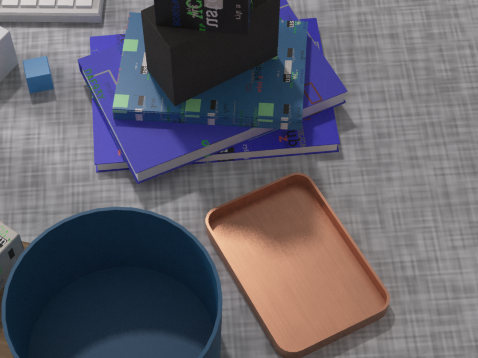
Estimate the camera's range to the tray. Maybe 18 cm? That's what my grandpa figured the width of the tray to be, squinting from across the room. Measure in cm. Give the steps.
Physical size: about 11.1 cm
Edges: (243, 295), (348, 233)
Size in the image = sqrt((348 - 243)^2 + (295 - 233)^2) = 122 px
Focal length: about 1080 px
Distance from the camera = focal length * physical size / size in the image = 1080 * 11.1 / 122 = 98.3 cm
